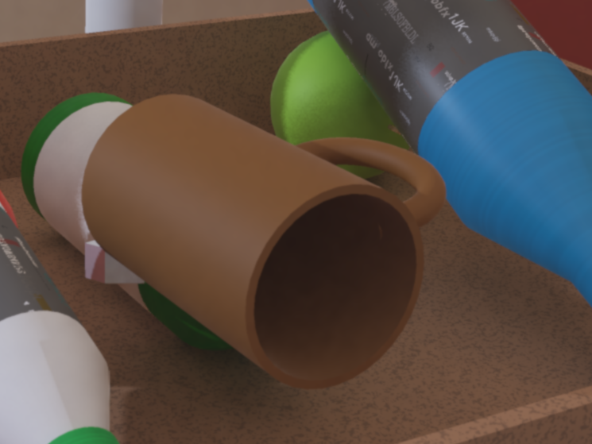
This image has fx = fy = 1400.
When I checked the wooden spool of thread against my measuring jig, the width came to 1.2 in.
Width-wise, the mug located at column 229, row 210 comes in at 2.7 in.
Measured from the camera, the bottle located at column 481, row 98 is 23.1 in away.
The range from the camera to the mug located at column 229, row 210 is 16.7 in.
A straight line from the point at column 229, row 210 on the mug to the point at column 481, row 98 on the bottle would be 7.9 in long.
